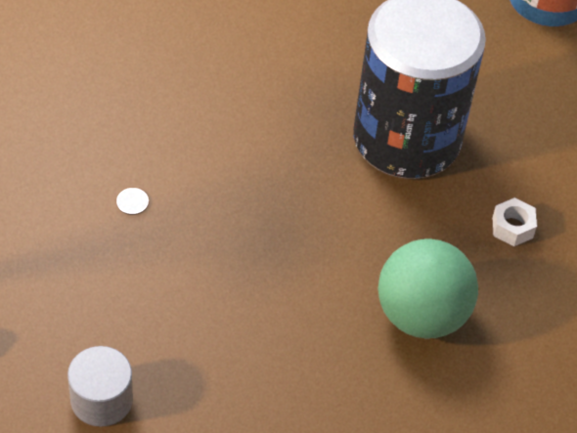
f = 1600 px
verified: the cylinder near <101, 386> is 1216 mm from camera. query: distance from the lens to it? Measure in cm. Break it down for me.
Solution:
Distance from the camera ~ 121.6 cm (your figure)
So the depth is 121.6 cm.
